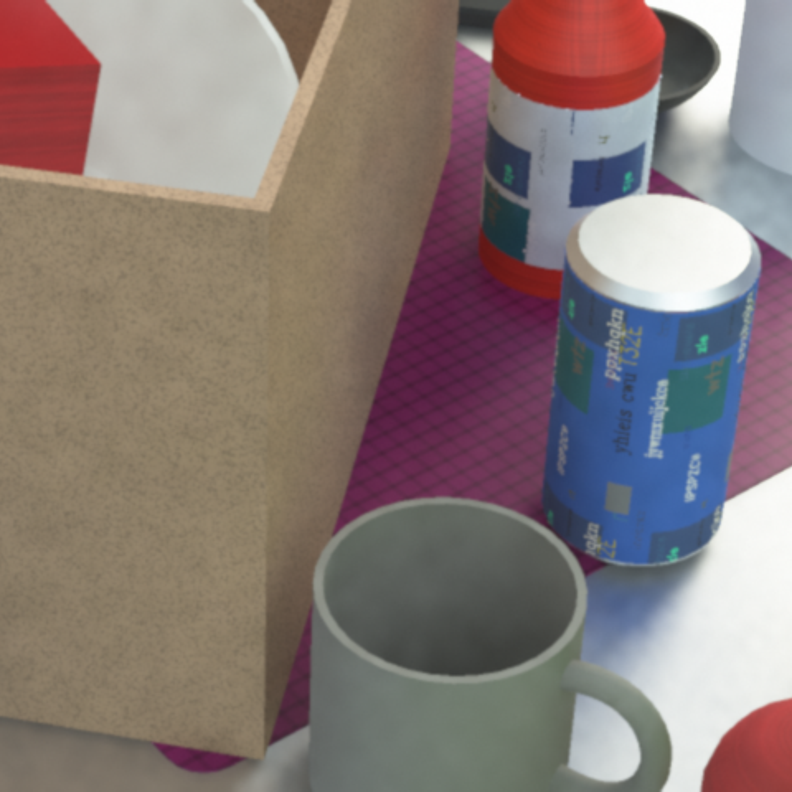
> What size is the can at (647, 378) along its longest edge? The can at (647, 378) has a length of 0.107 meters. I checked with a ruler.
0.107 meters.
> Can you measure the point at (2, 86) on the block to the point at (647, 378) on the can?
0.195 meters.
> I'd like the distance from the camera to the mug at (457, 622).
0.715 meters.
